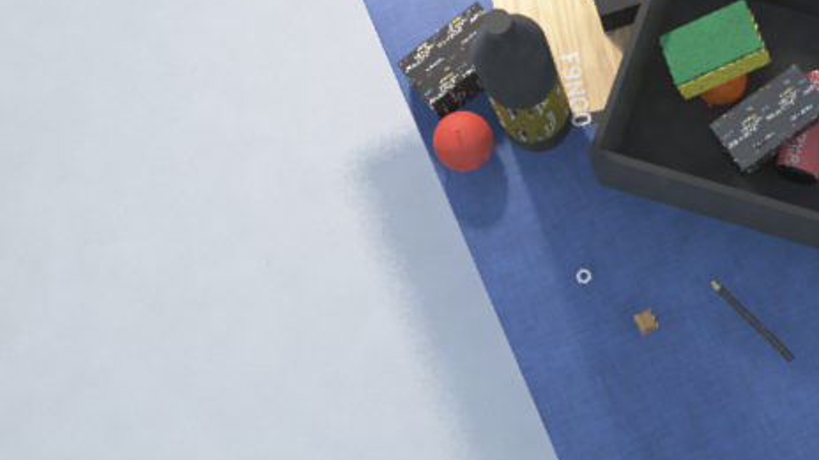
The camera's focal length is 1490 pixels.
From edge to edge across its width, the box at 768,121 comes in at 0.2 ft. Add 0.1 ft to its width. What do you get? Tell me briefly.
It works out to 0.3 ft.
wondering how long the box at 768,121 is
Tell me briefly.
0.4 ft.
